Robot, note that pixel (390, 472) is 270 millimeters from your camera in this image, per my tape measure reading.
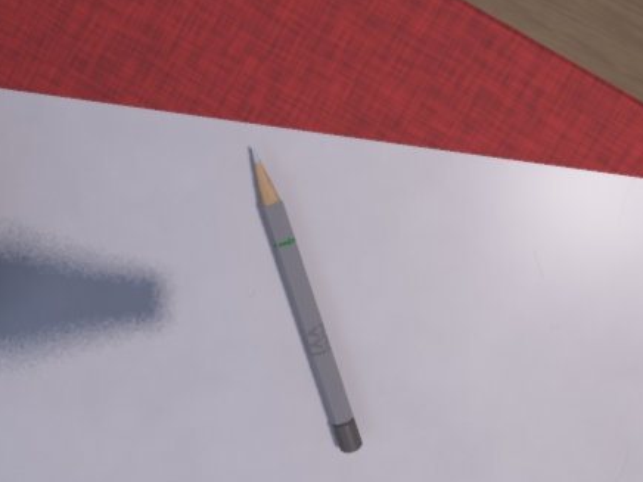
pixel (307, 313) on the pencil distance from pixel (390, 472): 59 millimeters
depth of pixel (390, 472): 270 millimeters
